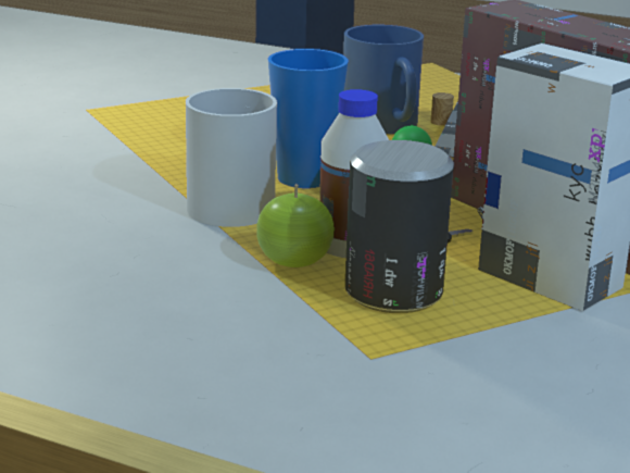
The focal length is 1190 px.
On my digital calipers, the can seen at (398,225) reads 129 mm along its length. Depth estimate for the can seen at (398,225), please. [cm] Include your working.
Actual size: about 12.9 cm (your figure)
Edge pixels: (394, 312), (403, 140)
Size in pixels = sqrt((403 - 394)^2 + (312 - 140)^2) = 172 px
Depth = focal length * actual size / size in pixels = 1190 * 12.9 / 172 = 89.2 cm
